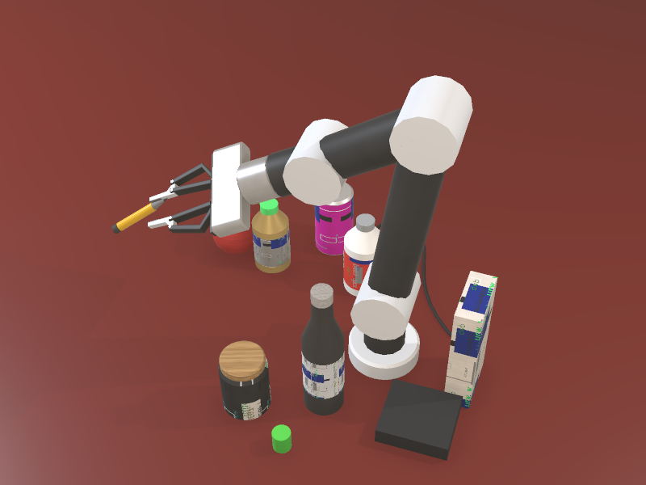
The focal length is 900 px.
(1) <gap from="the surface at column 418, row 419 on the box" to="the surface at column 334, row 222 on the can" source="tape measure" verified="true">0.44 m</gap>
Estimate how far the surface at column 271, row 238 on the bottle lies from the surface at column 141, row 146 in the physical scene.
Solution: approximately 0.53 m
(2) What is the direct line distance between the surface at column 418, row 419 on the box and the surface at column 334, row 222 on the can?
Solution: 0.44 m
